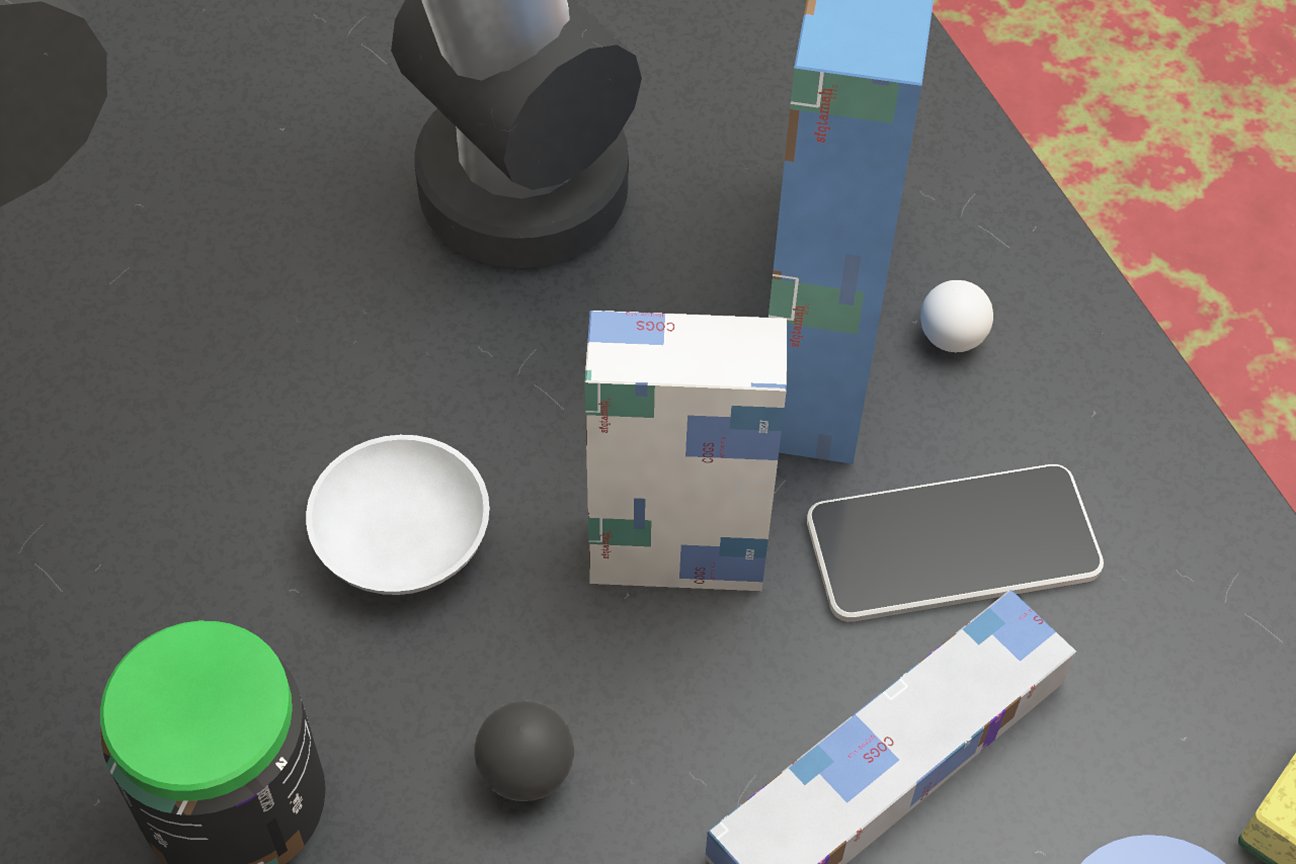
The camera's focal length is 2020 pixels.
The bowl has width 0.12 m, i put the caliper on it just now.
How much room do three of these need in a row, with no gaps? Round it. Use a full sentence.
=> Going by the figure you gave, it's 0.36 m.
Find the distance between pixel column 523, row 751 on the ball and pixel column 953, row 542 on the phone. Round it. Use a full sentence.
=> Taking depth into account, pixel column 523, row 751 on the ball and pixel column 953, row 542 on the phone are 0.33 m apart.
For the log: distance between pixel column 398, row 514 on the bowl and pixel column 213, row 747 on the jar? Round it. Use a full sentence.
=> Pixel column 398, row 514 on the bowl and pixel column 213, row 747 on the jar are 0.28 m apart.
